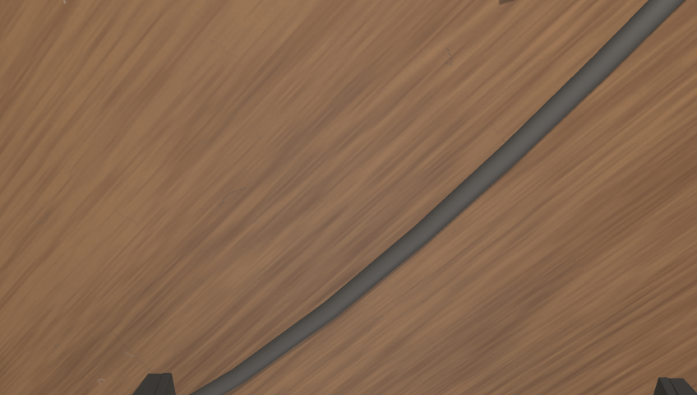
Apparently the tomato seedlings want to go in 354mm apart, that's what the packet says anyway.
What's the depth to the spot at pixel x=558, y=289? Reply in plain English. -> Its depth is about 240mm.
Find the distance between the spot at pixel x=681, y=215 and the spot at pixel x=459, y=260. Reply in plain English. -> I'd say 74mm.
